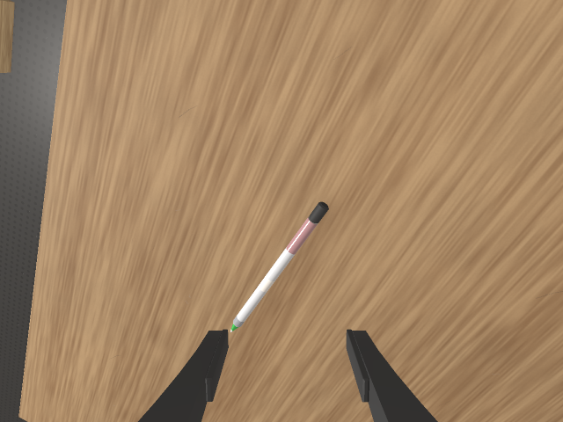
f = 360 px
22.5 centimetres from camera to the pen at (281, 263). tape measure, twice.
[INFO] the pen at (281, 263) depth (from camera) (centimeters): 22.5
